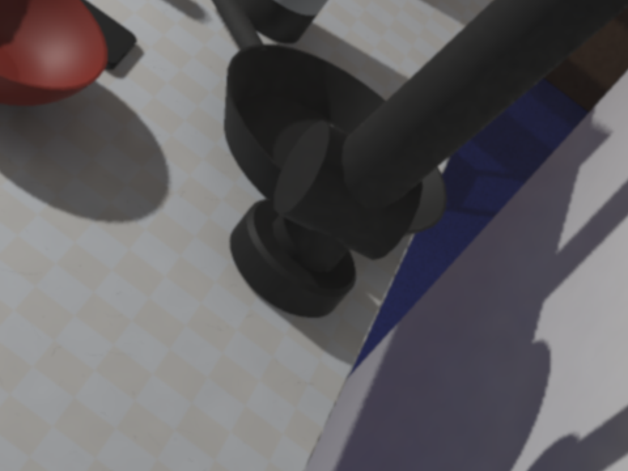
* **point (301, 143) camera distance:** 1155 millimetres.
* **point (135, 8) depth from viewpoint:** 1363 millimetres.
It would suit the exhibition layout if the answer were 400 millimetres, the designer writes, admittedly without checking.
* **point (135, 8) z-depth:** 1363 millimetres.
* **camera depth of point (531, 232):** 1944 millimetres.
